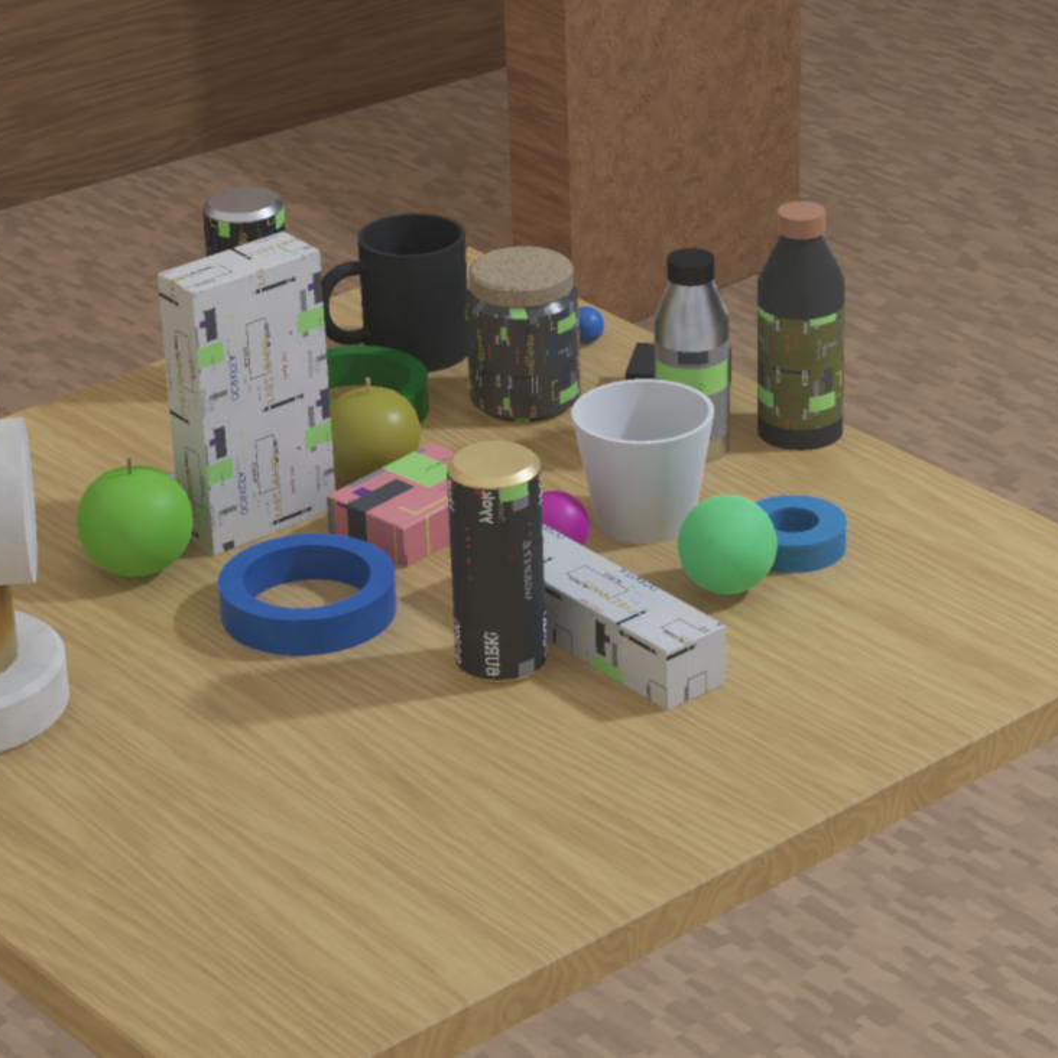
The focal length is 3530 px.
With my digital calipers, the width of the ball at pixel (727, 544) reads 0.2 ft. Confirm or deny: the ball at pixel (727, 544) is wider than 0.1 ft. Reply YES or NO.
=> YES
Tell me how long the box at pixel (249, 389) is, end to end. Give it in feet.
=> 0.6 ft
